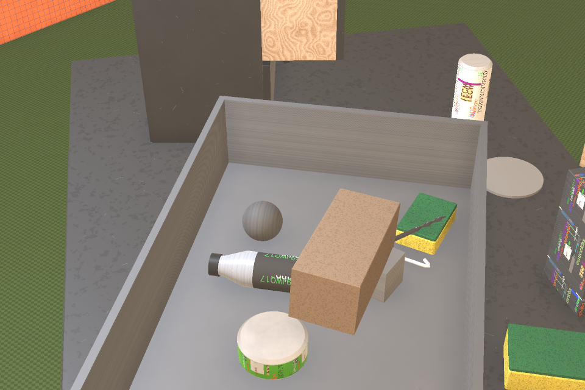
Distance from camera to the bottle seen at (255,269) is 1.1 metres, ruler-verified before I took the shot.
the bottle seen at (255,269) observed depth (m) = 1.1
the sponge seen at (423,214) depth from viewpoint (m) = 1.203
